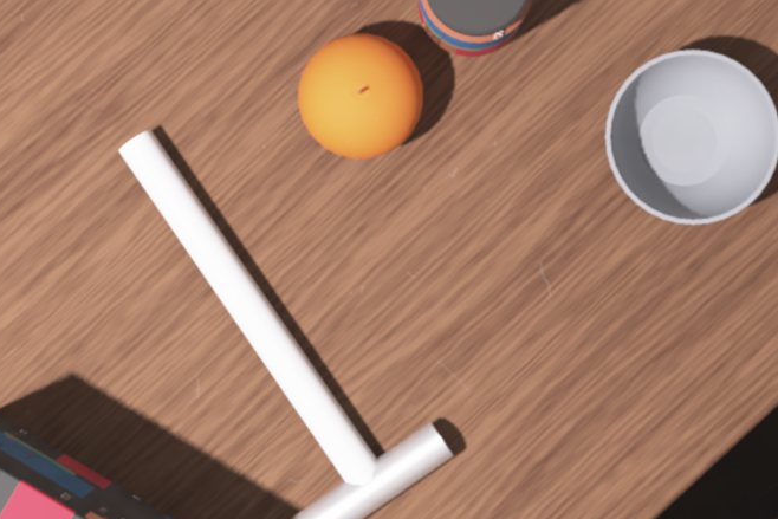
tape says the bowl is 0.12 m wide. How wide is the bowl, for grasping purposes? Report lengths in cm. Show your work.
Physical span = 12.0 cm (as stated)
There's nothing to calculate: the width is 12.0 cm.
